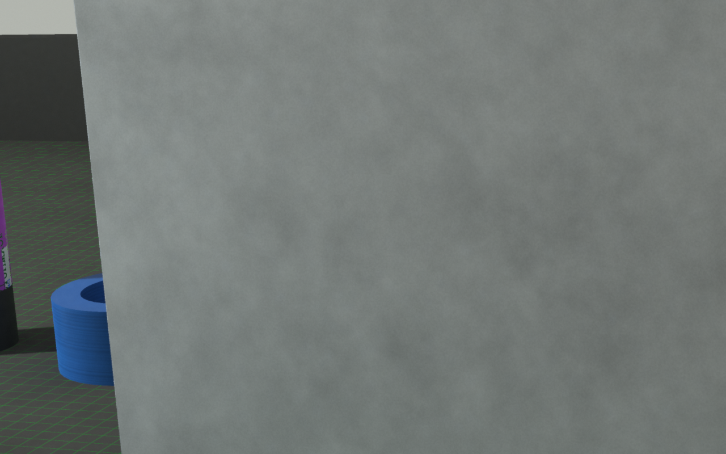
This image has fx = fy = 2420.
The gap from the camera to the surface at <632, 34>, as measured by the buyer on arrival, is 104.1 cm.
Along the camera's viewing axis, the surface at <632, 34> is 104.1 cm out.
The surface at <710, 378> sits 105.8 cm from the camera.
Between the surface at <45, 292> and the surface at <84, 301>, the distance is 23.6 cm.
